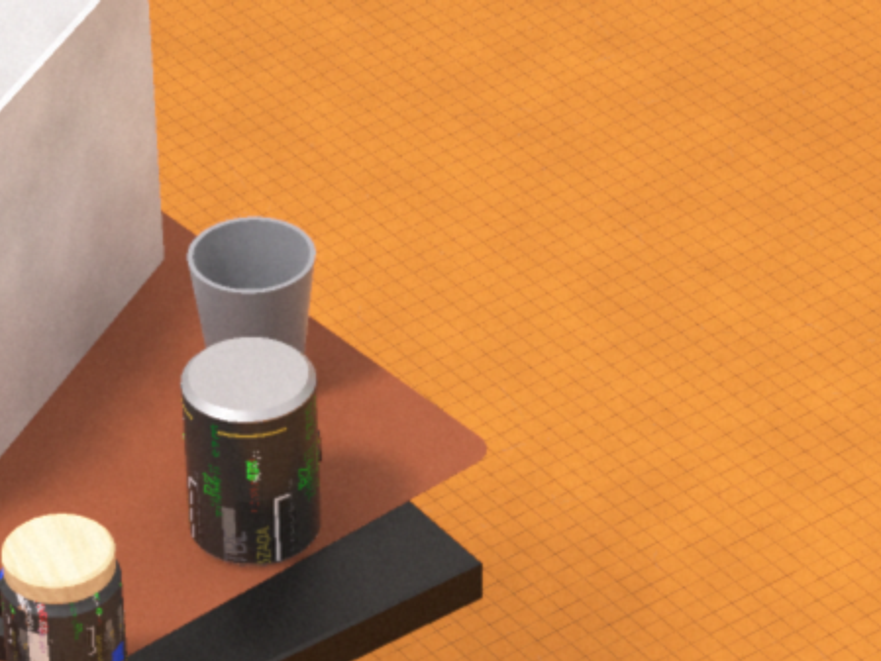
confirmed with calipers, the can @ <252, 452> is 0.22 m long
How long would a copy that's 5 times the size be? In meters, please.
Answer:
1.1 m
